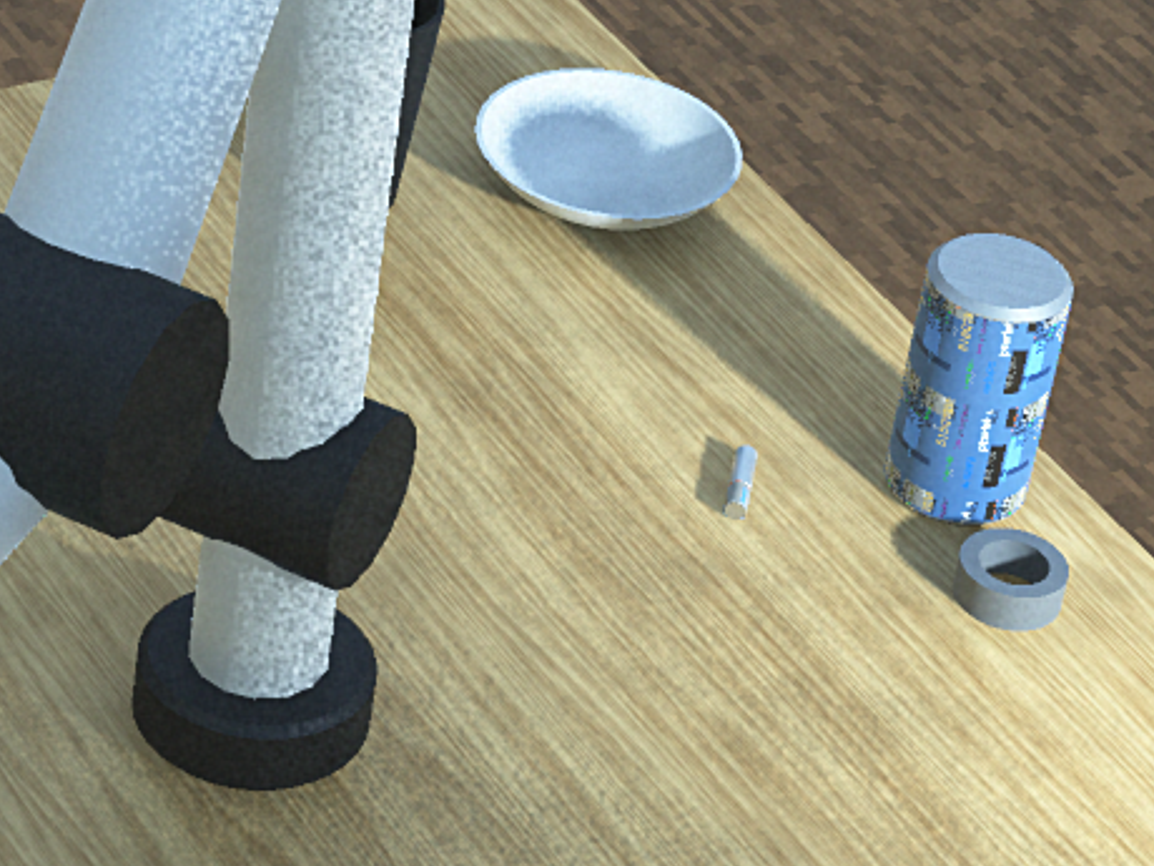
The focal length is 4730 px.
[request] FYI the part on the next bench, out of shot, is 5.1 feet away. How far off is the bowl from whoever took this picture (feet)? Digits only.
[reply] 7.8
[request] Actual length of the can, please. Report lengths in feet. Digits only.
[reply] 0.4
